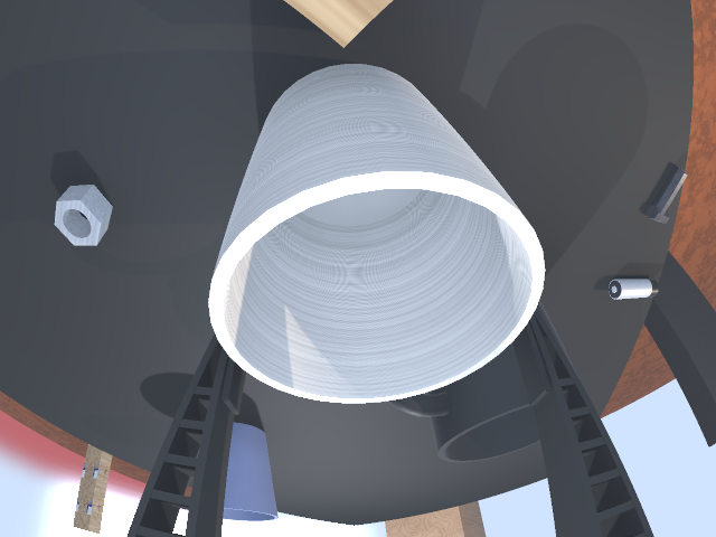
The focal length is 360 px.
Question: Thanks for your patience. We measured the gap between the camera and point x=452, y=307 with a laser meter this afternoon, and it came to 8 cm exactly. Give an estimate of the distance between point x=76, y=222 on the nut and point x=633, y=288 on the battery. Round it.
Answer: roughly 26 cm

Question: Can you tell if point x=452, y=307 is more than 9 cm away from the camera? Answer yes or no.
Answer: no

